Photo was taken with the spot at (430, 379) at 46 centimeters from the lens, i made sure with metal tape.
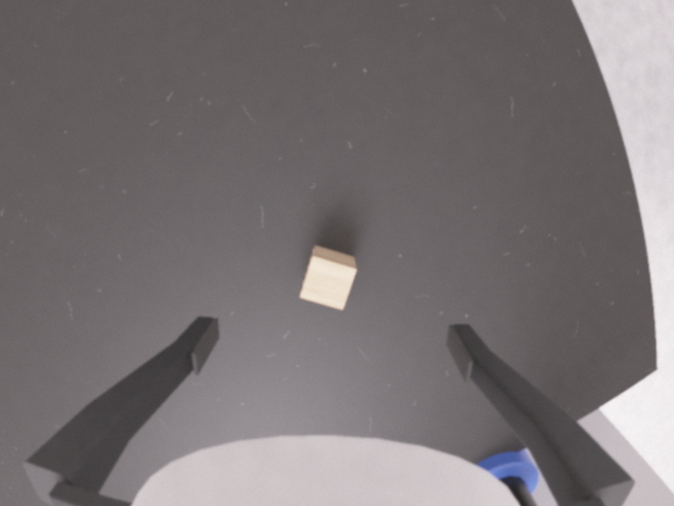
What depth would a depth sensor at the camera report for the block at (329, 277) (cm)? 38.1
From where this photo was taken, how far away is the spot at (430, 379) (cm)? 46
